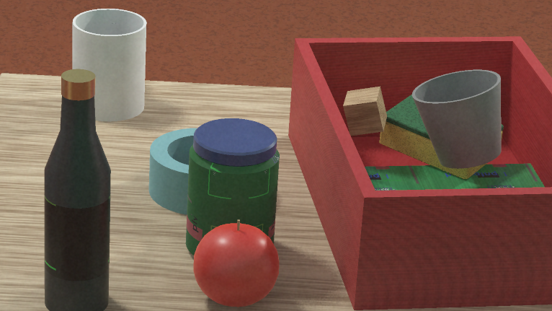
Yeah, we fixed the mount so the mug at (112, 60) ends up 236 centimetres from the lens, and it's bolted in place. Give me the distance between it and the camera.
236 centimetres
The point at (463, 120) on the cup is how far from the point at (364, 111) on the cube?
16 centimetres
